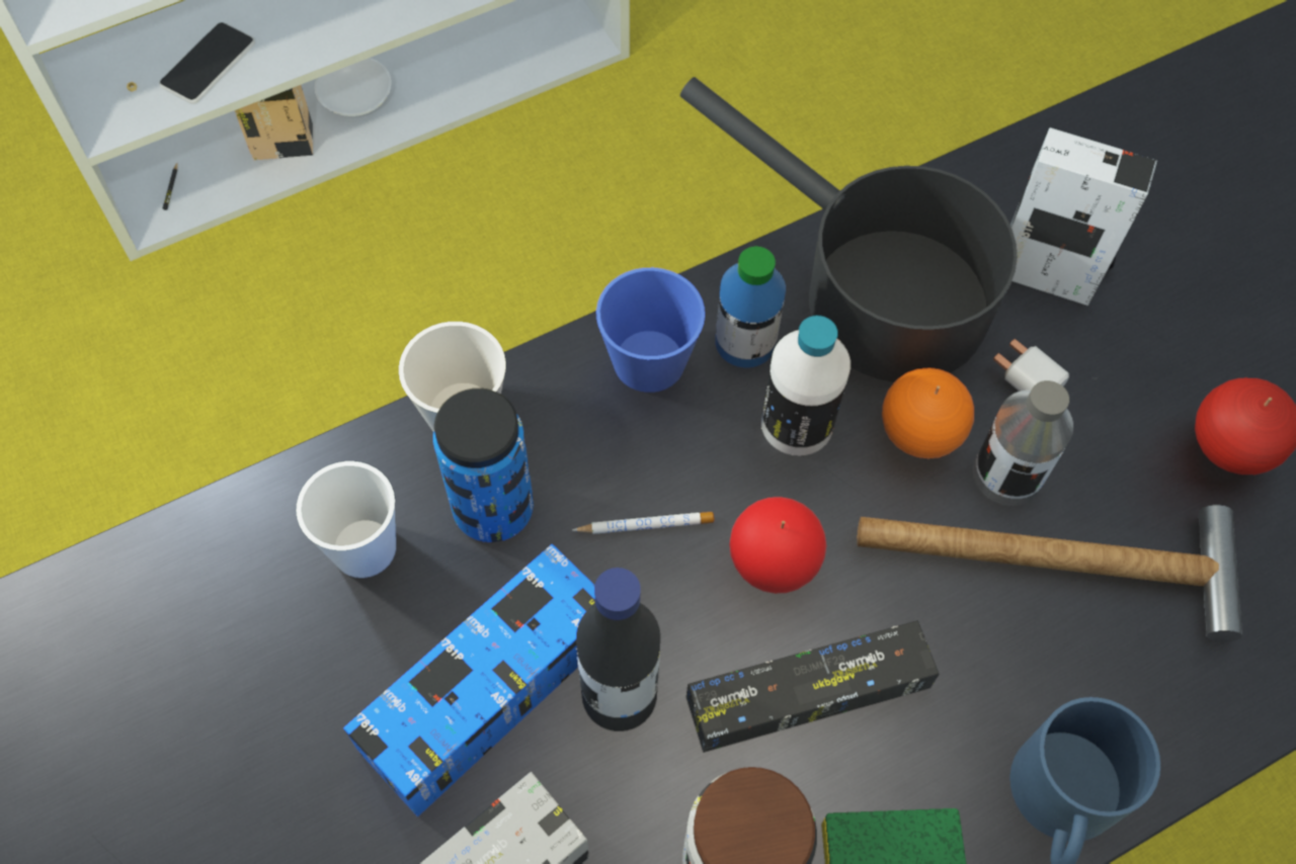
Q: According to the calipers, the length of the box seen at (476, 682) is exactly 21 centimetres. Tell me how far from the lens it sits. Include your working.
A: True span ≈ 21.0 cm (your figure)
Endpoints: (379, 773), (590, 582)
Apparent span = √((590 − 379)² + (773 − 582)²) = 285 px
Focal length ≈ 1410 px
Distance = focal length × true span ÷ apparent span = 1410 × 21.0 ÷ 285 = 103.9 cm
